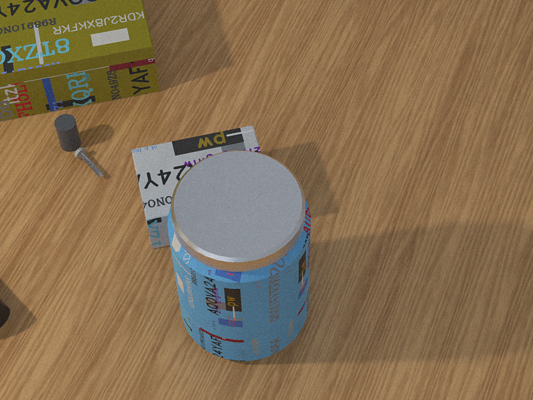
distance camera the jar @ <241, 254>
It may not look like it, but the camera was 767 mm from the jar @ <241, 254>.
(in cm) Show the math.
Distance from the camera ≈ 76.7 cm (your figure)
No estimate is needed, so the answer is 76.7 cm.
